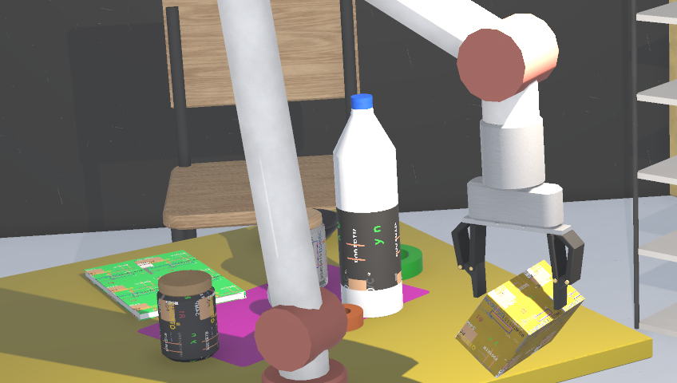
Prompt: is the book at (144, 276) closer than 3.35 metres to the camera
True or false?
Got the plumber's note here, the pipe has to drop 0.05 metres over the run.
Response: true

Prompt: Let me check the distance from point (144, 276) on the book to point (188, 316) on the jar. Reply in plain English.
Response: The direct distance between point (144, 276) on the book and point (188, 316) on the jar works out to 0.37 metres.

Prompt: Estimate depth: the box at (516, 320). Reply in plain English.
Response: The distance from the camera to the box at (516, 320) is 2.01 metres.

